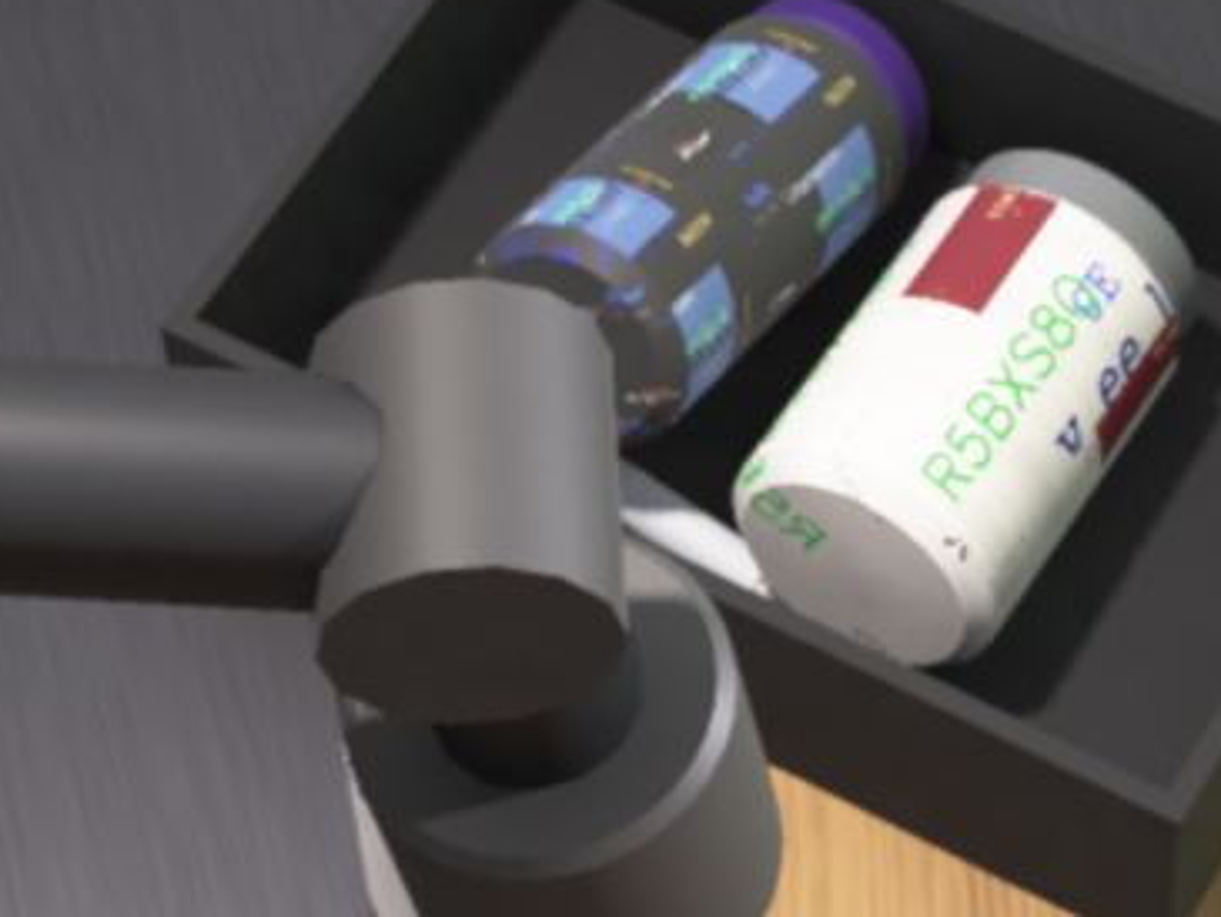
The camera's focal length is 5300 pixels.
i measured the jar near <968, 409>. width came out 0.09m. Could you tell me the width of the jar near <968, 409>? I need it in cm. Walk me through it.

Real span = 9.0 cm (from the question)
There's nothing to calculate: the width is 9.0 cm.
